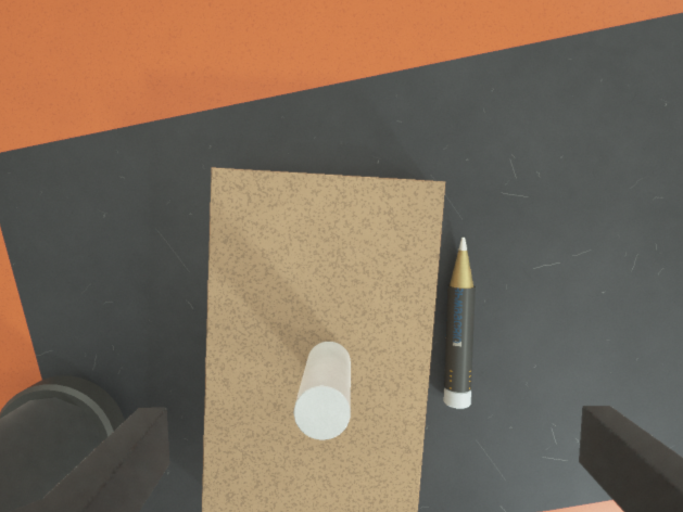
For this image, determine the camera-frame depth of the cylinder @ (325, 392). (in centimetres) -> Roughly 21.7 cm from the viewpoint.
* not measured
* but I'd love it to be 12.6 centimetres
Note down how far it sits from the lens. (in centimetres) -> Close to 21.7 cm.
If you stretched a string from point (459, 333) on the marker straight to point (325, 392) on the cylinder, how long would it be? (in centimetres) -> It comes to 13.8 cm.
